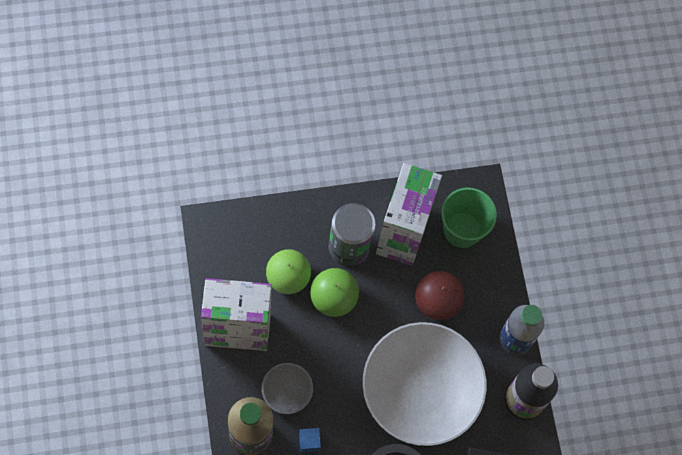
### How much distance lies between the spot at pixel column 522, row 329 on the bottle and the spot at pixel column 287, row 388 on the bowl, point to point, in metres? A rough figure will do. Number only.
0.4

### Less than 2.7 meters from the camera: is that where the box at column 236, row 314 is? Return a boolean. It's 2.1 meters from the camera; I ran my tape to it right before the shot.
true

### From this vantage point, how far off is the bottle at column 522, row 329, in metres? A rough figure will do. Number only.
2.2

